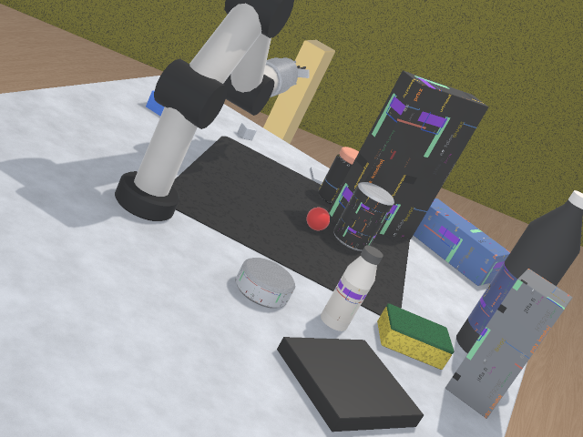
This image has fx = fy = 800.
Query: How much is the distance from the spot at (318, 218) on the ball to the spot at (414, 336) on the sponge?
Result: Approx. 330 millimetres.
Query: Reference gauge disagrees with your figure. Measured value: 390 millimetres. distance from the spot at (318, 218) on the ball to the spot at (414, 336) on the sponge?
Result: 390 millimetres.
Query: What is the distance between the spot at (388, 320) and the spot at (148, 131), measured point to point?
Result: Approx. 726 millimetres.
